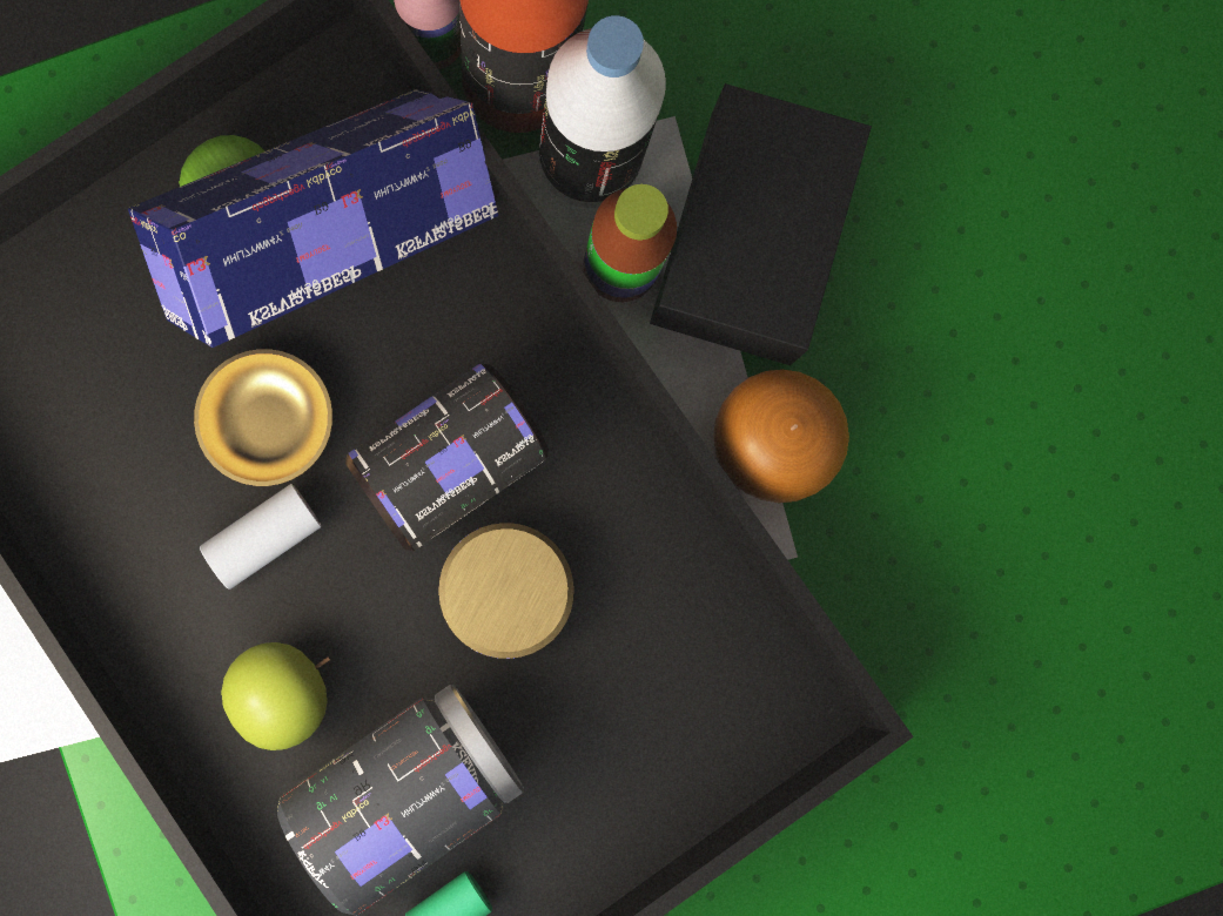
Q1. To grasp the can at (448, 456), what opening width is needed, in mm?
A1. 71

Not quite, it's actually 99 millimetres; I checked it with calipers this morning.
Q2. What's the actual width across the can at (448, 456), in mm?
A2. 99

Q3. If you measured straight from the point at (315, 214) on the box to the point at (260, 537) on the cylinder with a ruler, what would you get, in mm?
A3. 291

